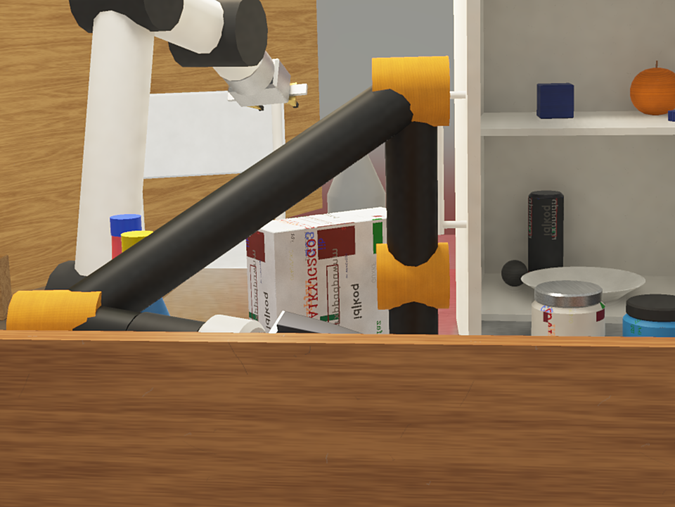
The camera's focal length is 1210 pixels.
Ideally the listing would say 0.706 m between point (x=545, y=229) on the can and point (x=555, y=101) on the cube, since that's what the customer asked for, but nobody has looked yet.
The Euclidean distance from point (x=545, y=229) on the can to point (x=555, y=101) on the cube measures 0.204 m.
